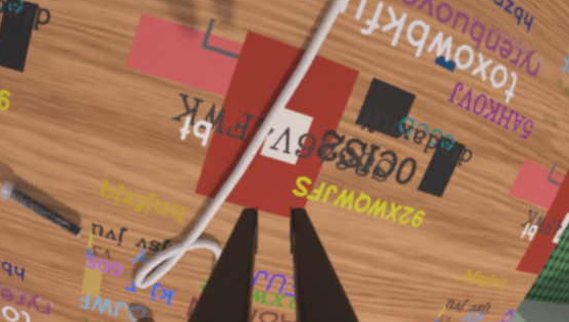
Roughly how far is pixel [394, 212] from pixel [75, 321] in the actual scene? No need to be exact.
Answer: About 23 cm.
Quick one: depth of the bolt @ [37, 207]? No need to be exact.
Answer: About 20 cm.
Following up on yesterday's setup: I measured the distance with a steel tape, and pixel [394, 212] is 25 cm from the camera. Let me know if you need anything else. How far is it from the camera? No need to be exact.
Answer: 25 cm.
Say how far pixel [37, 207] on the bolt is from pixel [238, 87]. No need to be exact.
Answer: About 13 cm.
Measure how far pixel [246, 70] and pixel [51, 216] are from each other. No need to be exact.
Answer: About 14 cm.
